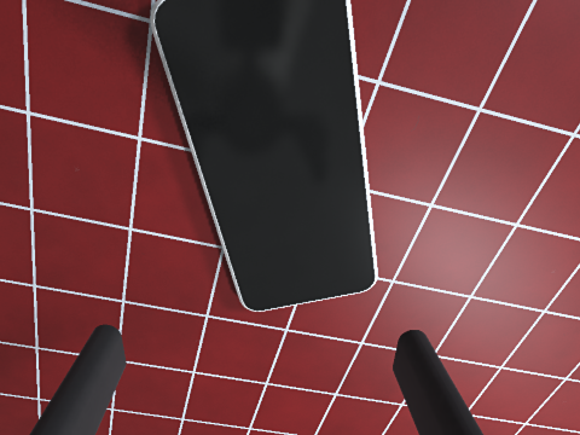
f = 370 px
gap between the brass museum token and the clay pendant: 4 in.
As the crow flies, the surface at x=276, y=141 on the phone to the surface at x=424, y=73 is 3 in.
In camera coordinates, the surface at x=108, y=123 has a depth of 6 in.
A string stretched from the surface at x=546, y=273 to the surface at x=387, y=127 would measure 5 in.
